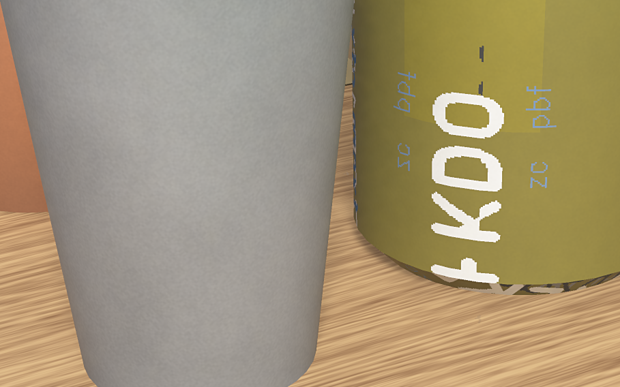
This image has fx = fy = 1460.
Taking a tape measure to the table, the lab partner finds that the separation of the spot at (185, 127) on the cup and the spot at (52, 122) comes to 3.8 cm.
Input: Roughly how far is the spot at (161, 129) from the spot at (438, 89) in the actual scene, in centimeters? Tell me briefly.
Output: I get 10.9 centimetres.
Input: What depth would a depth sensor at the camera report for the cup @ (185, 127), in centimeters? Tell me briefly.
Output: The depth is 36.3 centimetres.
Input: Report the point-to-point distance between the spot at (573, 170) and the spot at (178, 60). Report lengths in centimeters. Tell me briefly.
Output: 14.5 centimetres
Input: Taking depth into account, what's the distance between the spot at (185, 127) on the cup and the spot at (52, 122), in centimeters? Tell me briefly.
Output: It's 3.8 centimetres, as stated.
